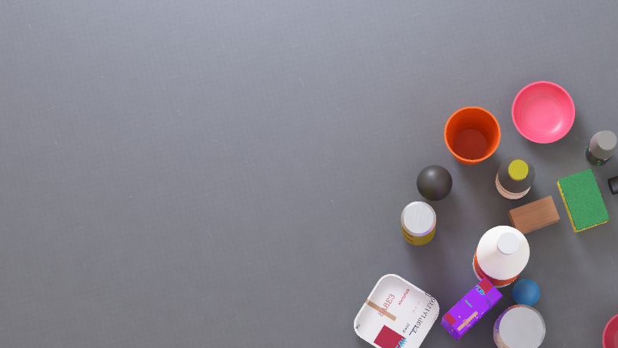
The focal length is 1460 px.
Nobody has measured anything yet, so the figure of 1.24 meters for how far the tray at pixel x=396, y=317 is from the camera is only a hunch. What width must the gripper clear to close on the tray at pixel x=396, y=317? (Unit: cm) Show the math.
Depth ~ 229.7 cm
Edge pixels: (367, 299), (426, 335)
Size in the image = sqrt((426 - 367)**2 + (335 - 299)**2) = 69 px
Physical size = depth * size in the image / focal length = 229.7 * 69 / 1460 = 10.9 cm
